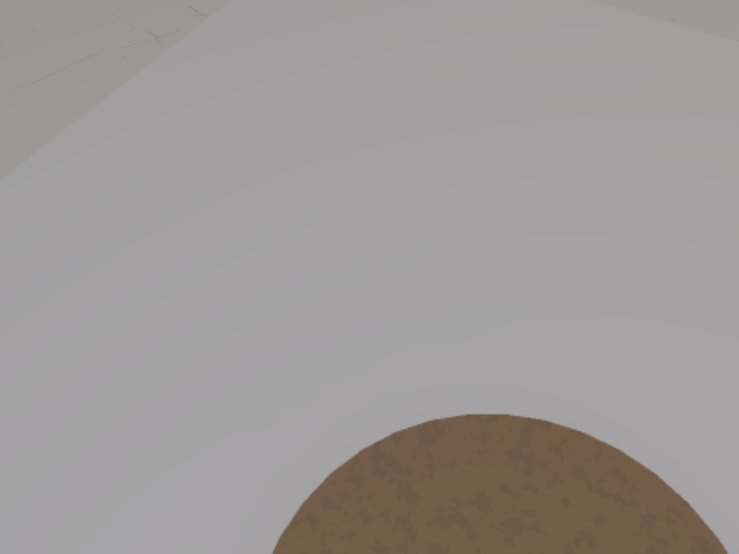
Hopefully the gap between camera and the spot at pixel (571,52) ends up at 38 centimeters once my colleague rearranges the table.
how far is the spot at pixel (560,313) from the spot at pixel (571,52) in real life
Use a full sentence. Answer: The straight-line distance between the spot at pixel (571,52) and the spot at pixel (560,313) is 11 centimeters.
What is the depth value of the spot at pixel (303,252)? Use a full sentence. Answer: Seen from the camera, the spot at pixel (303,252) lies at a depth of 22 centimeters.
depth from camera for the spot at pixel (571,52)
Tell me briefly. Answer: The depth of the spot at pixel (571,52) is 27 centimeters.
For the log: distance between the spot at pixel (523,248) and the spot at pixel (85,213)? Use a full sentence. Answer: The direct distance between the spot at pixel (523,248) and the spot at pixel (85,213) works out to 13 centimeters.
